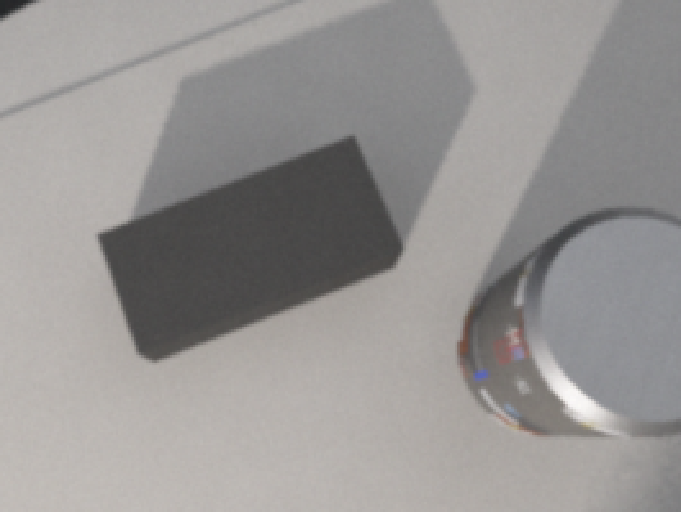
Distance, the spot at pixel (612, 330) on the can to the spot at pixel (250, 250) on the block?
approx. 140 mm
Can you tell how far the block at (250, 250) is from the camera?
approx. 349 mm
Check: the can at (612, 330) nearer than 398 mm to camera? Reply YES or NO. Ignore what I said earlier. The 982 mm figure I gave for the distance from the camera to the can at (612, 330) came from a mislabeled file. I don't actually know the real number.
YES
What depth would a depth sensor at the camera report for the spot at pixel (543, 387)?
approx. 275 mm
